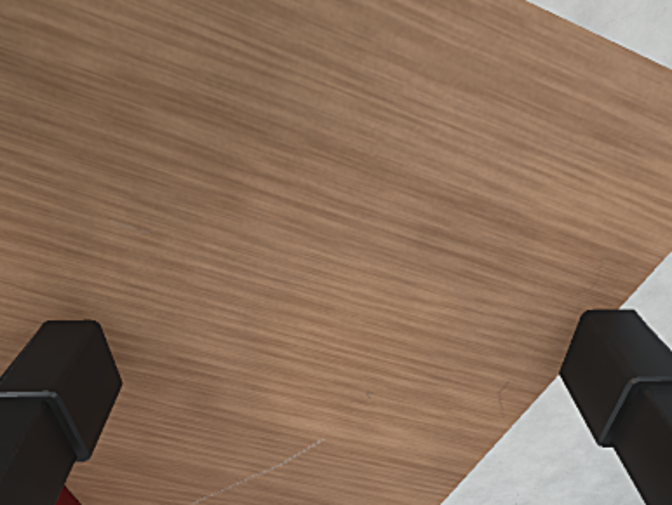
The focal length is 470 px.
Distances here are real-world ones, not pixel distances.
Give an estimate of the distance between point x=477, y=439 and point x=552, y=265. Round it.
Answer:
Around 5 cm
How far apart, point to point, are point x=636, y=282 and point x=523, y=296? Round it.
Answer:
Around 2 cm
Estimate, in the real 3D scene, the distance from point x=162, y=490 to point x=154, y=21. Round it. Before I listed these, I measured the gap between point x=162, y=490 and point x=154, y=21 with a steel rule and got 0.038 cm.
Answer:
It looks closer to 11 cm, so I'd double-check that 0.038 cm.
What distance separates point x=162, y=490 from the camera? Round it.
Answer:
Around 12 cm
